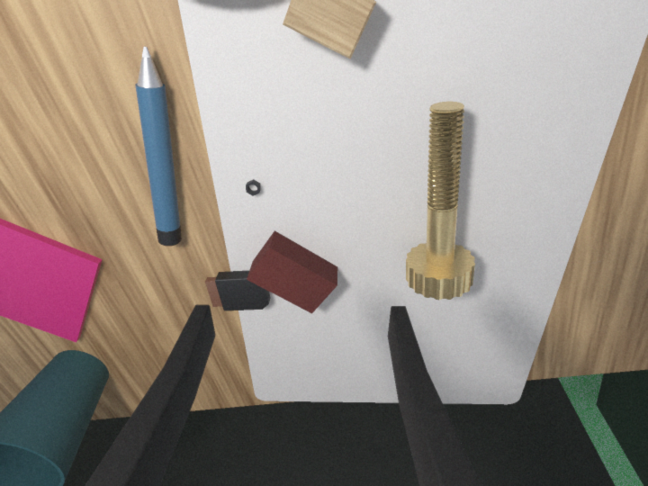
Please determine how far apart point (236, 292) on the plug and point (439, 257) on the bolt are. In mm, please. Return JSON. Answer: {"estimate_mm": 163}
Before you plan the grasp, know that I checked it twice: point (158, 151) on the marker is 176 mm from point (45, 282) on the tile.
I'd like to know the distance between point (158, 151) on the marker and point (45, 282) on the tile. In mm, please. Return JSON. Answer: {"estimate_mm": 176}
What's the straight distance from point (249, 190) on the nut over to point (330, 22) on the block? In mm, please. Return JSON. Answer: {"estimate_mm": 125}
